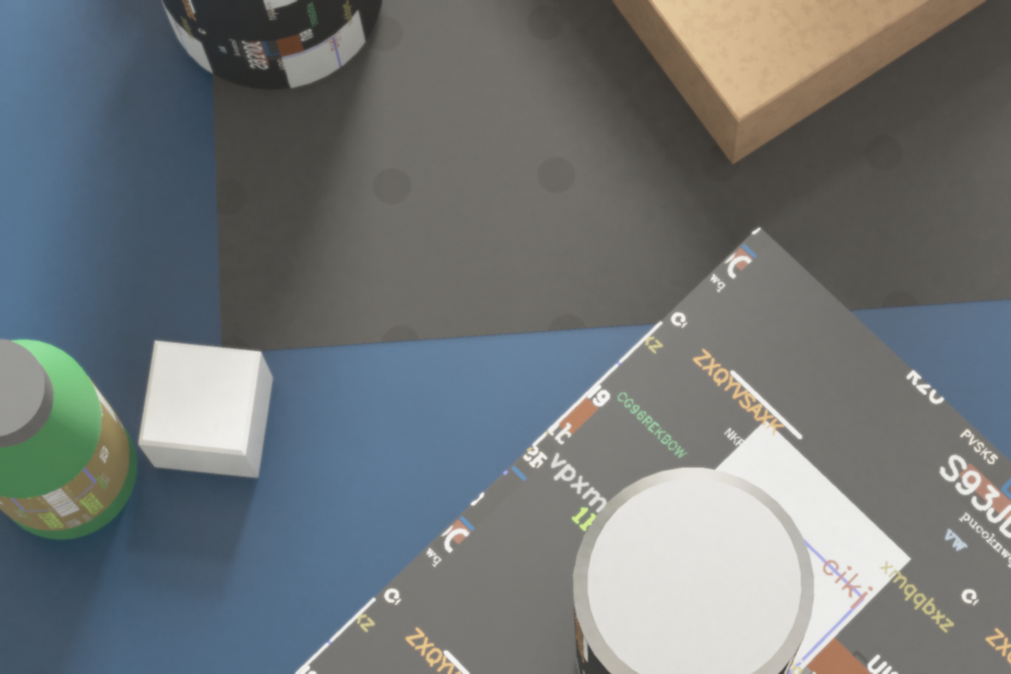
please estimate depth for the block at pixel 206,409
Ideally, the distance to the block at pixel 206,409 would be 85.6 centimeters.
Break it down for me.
True size: about 4.0 cm
Edge pixels: (145, 402), (266, 415)
Size in the image = sqrt((266 - 145)^2 + (415 - 402)^2) = 122 px
Focal length: about 2580 px
Distance = focal length * true size / size in the image = 2580 * 4.0 / 122 = 84.6 cm
